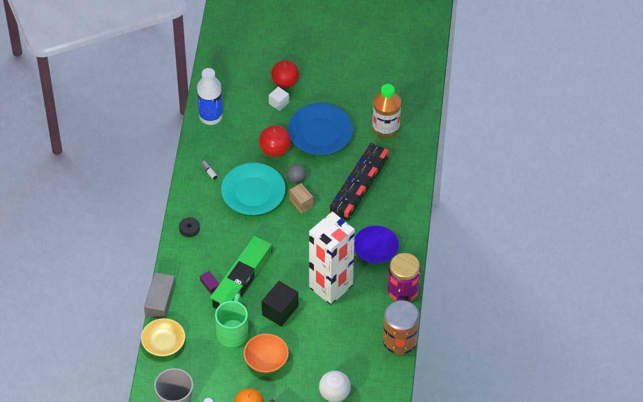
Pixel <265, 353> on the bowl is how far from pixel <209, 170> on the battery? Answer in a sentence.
I get 0.49 m.
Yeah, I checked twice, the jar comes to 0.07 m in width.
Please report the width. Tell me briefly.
0.07 m
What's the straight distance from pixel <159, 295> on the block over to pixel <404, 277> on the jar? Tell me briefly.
Straight line: 0.55 m.
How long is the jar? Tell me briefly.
0.11 m.
